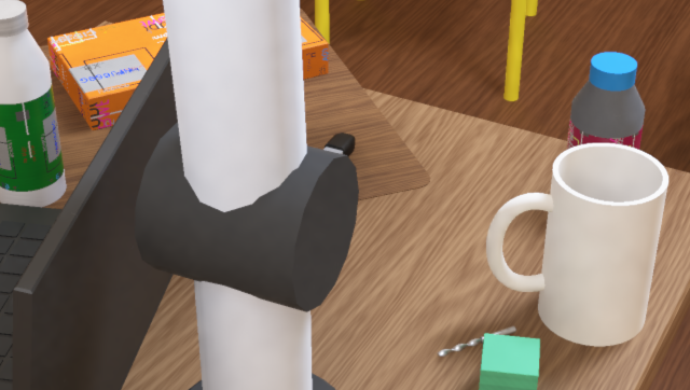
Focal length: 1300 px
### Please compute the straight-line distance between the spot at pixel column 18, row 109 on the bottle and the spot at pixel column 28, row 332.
36.3cm

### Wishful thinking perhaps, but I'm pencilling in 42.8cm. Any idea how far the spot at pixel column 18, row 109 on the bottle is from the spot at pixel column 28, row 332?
36.3cm

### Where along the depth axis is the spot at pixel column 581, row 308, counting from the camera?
77.5cm

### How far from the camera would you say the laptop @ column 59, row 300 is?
56.1cm

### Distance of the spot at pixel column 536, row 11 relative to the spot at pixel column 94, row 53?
193.2cm

